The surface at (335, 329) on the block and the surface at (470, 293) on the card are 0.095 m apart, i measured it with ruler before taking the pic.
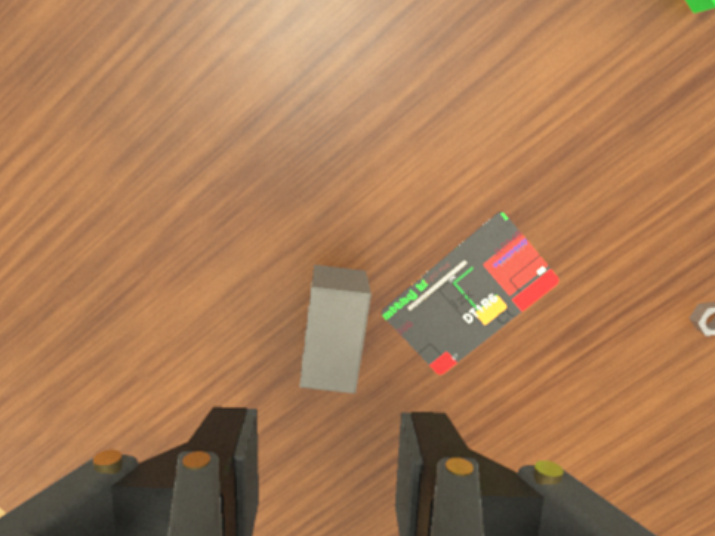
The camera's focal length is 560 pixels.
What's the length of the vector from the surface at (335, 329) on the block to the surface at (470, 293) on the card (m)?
0.095 m
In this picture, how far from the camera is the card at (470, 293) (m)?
approx. 0.344 m
